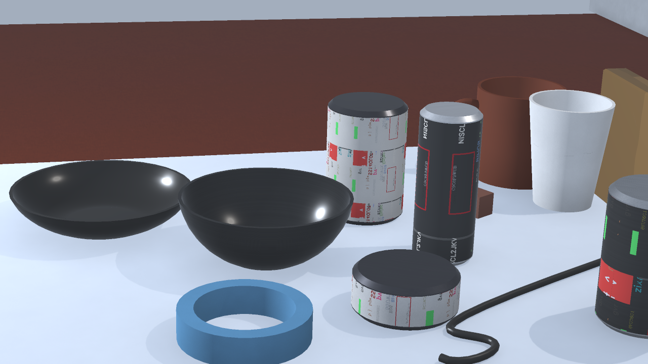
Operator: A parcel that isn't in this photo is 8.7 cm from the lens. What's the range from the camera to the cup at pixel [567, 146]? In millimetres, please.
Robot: 1162 millimeters.
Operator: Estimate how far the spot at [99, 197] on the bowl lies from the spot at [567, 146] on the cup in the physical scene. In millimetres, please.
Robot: 445 millimeters.
